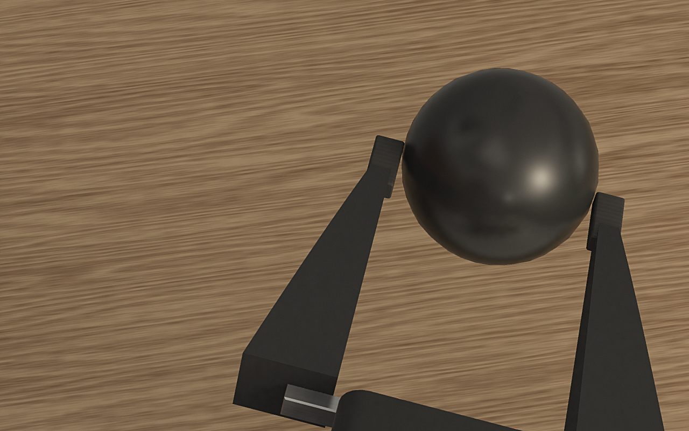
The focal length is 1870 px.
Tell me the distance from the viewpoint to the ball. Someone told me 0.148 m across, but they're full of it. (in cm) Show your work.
Real span: about 6.5 cm
Endpoints: (401, 166), (598, 166)
Span in the image = 598 - 401 = 197 px
Depth = focal length * real span / span in the image = 1870 * 6.5 / 197 = 61.7 cm
